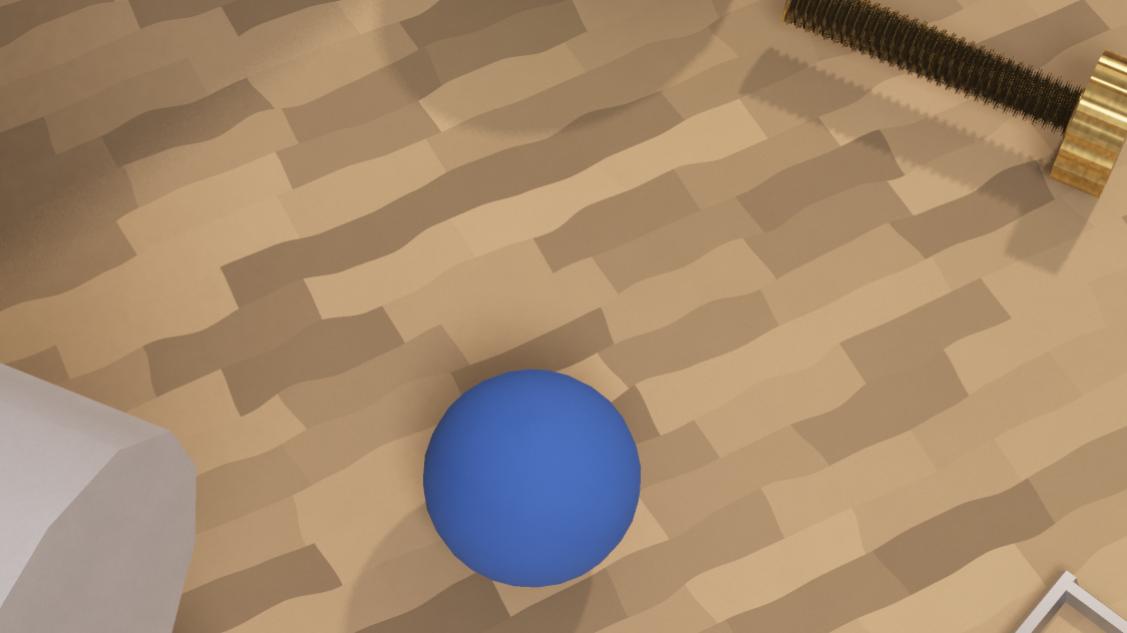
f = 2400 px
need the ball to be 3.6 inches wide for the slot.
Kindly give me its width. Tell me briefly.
Around 1.5 inches, I'd say.
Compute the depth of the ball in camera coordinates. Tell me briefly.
Looks like 16.5 inches.
